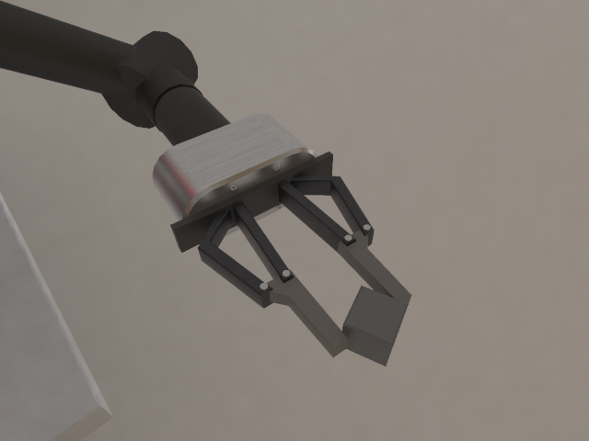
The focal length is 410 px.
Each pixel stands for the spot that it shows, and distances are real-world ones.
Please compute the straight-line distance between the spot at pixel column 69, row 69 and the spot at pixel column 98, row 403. 283 mm
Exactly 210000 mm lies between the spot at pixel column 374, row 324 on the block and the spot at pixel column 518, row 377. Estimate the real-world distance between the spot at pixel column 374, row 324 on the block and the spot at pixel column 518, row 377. Roughly 1029 mm. The 210000 mm figure must have the wrong number or unit.
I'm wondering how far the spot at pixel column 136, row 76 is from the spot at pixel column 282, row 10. 2619 mm
